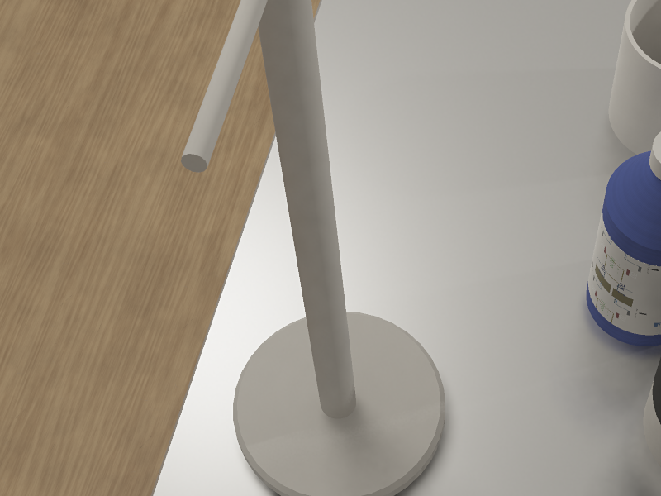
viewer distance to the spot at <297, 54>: 518mm
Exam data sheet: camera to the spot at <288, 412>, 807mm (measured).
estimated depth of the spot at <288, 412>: 807mm
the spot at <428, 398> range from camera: 806mm
